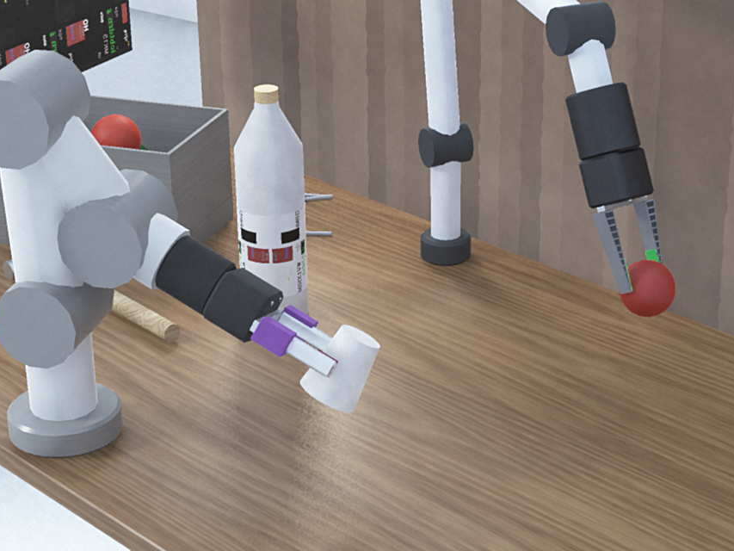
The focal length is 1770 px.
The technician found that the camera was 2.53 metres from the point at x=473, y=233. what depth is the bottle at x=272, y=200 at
That's 1.97 metres.
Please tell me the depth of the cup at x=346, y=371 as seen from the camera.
Depth: 1.67 metres.
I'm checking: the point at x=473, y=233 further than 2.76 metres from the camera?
no
